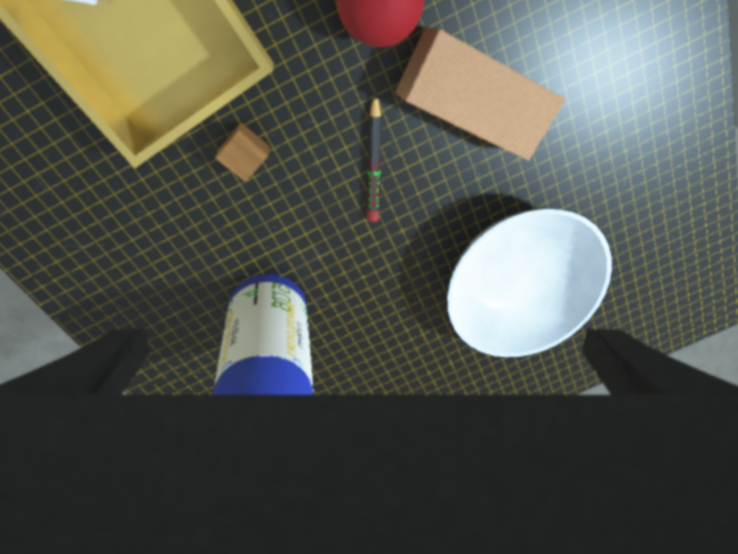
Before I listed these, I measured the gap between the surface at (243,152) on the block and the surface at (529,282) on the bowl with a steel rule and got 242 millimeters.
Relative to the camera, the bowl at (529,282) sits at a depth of 397 millimeters.
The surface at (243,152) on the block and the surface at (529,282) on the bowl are 242 millimeters apart.
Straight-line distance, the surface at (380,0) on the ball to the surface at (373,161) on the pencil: 100 millimeters.
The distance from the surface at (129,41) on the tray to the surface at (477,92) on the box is 201 millimeters.
